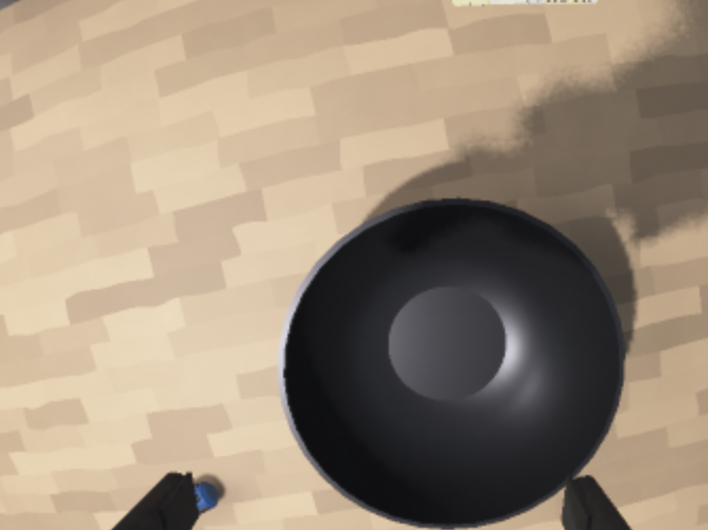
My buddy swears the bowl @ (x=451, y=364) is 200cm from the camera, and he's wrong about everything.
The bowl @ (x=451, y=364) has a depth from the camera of 32.9cm.
